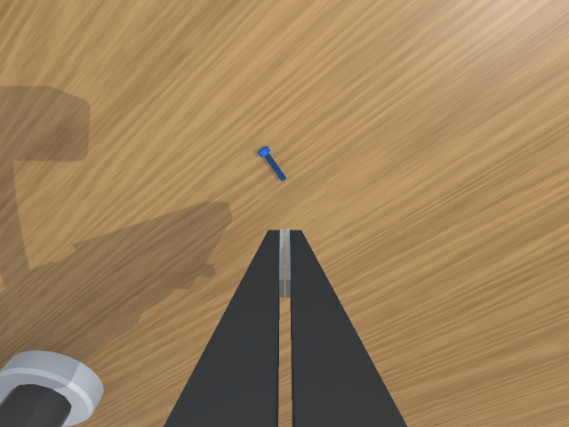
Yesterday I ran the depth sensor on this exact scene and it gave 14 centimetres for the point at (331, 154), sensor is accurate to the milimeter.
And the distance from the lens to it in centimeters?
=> 14
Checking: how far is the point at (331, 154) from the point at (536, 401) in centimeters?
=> 25.5
